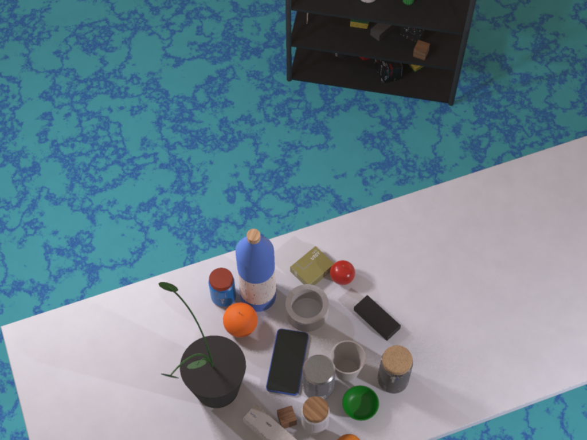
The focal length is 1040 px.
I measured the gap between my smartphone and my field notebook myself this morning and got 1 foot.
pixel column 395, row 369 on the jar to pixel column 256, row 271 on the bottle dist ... 1.2 feet
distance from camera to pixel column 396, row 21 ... 11.1 feet
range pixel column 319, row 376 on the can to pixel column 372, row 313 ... 0.8 feet
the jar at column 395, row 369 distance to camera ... 7.6 feet
